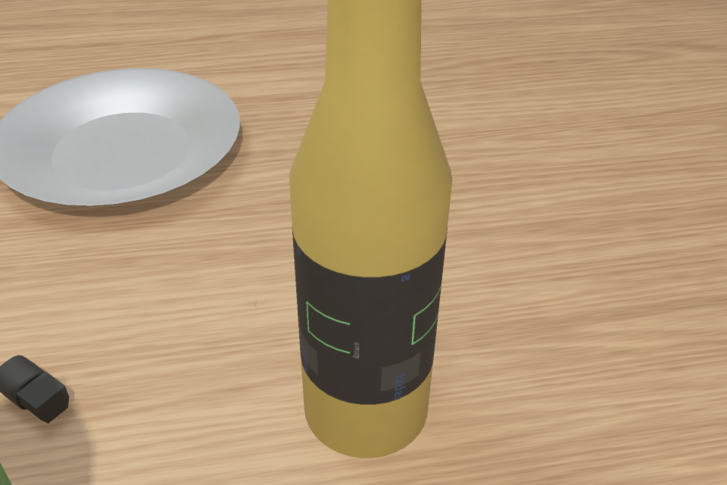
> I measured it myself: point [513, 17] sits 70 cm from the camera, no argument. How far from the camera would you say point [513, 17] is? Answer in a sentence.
The depth of point [513, 17] is 70 cm.
